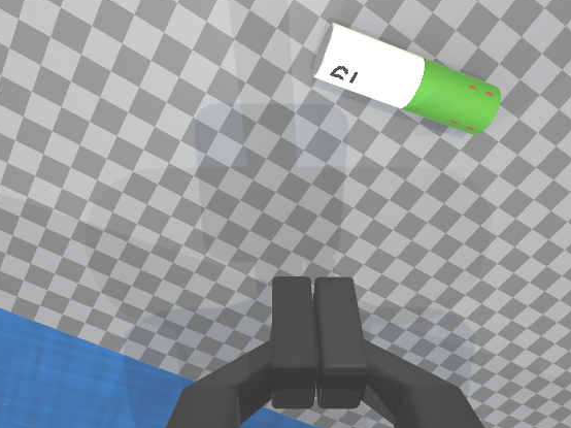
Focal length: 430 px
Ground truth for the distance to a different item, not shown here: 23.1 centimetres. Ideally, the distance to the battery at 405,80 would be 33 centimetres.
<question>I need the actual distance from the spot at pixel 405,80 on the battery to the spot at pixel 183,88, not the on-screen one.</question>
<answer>6.2 centimetres.</answer>
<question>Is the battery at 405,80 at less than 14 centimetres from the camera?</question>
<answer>Yep.</answer>
